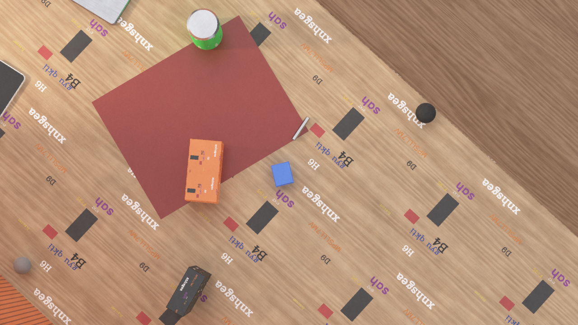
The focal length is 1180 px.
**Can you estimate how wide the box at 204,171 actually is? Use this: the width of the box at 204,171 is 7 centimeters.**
7 centimeters.

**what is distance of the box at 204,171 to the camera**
247 centimeters.

